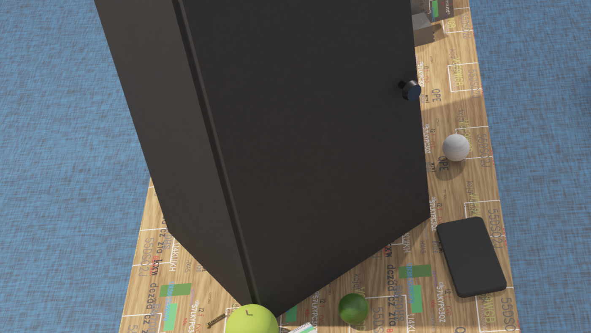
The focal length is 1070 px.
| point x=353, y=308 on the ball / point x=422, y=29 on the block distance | 0.66 m |
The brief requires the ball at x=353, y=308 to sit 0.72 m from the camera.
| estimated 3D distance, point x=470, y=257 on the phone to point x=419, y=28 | 0.55 m |
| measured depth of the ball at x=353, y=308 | 1.45 m |
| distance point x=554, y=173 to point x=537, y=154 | 0.08 m |
